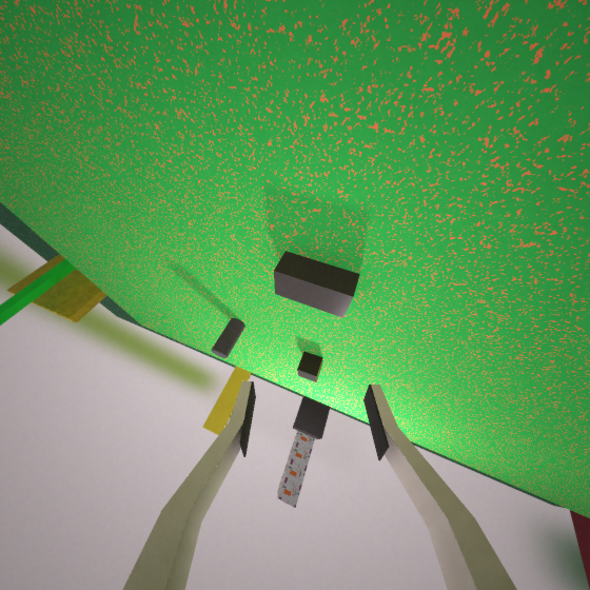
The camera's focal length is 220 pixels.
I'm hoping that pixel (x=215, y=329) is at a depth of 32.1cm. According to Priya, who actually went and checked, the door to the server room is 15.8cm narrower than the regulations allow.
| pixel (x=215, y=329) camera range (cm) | 49.9 |
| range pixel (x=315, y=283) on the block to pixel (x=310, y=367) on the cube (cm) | 23.3 |
